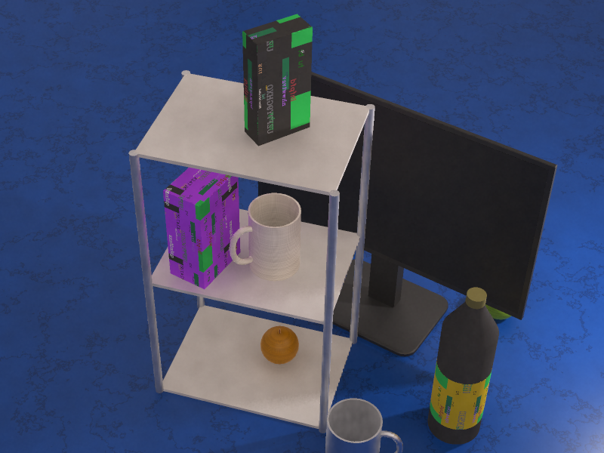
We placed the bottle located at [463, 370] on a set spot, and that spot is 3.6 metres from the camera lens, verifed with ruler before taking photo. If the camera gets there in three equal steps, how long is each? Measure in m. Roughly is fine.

1.2 metres.

